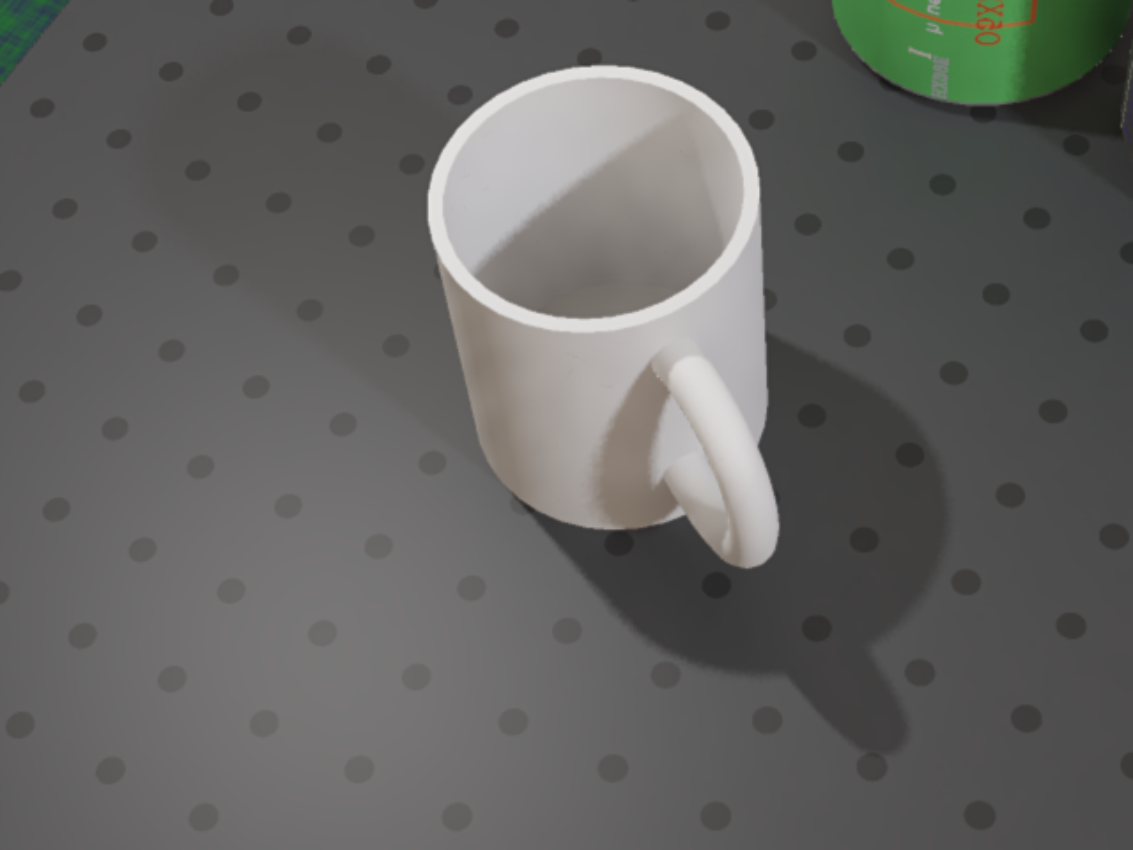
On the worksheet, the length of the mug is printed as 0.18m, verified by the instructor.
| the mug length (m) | 0.18 |
